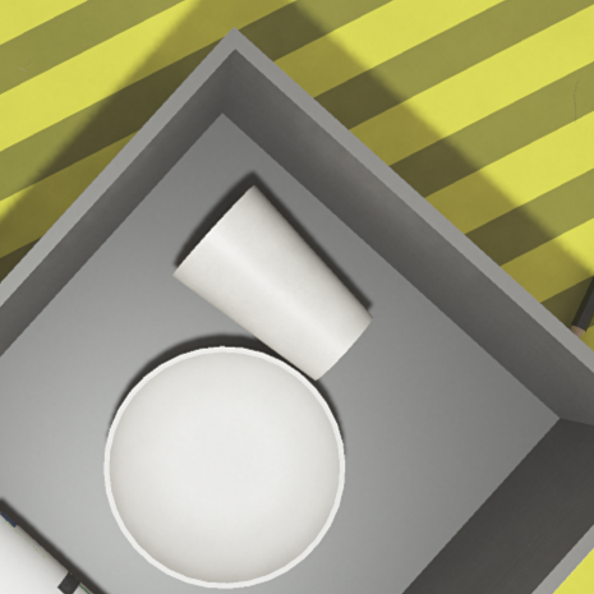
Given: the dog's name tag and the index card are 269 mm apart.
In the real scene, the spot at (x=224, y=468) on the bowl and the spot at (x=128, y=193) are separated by 202 mm, point to point.
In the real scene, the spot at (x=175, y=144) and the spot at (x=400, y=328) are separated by 199 mm, point to point.
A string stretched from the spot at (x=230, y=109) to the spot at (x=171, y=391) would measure 176 mm.
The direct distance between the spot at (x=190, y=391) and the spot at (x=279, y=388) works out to 55 mm.
